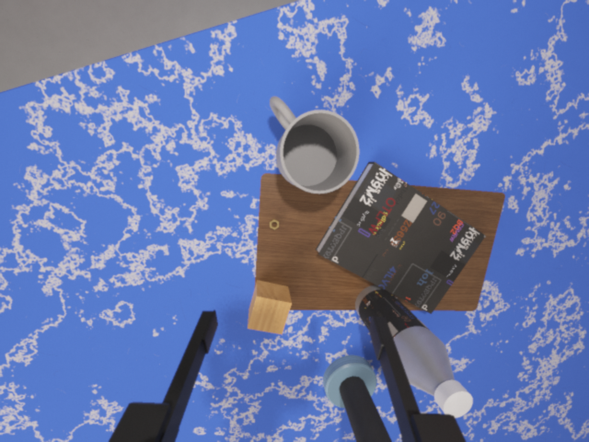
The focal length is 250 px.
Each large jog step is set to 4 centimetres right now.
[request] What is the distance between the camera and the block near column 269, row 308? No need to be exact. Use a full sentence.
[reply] The depth of the block near column 269, row 308 is 34 centimetres.
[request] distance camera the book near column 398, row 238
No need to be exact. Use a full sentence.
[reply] Relative to the camera, the book near column 398, row 238 sits at a depth of 37 centimetres.
